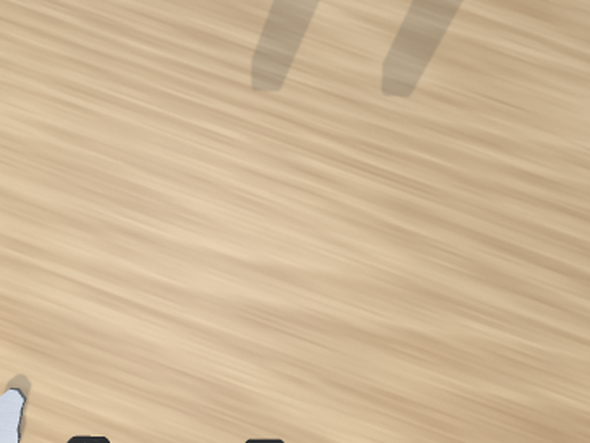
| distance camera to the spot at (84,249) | 7.2 inches |
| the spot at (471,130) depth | 7.8 inches |
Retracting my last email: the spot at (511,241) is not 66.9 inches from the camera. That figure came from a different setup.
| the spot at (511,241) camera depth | 7.8 inches |
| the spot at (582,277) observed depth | 7.9 inches |
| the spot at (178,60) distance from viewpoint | 7.3 inches |
